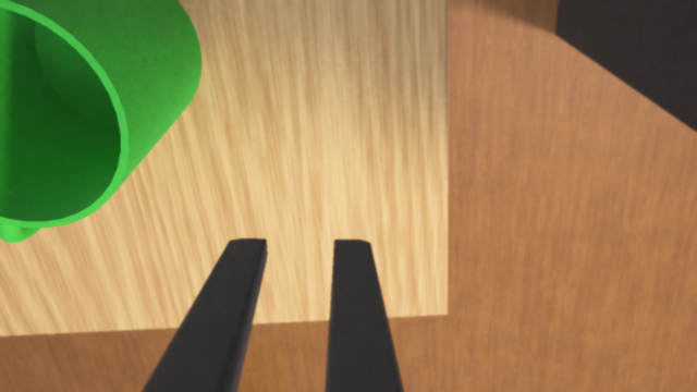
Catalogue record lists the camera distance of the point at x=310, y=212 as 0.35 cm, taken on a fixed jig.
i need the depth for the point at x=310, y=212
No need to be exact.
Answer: It looks closer to 0.35 meters, so I'd double-check that 0.35 cm.
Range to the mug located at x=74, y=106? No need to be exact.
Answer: 0.32 meters from the camera.
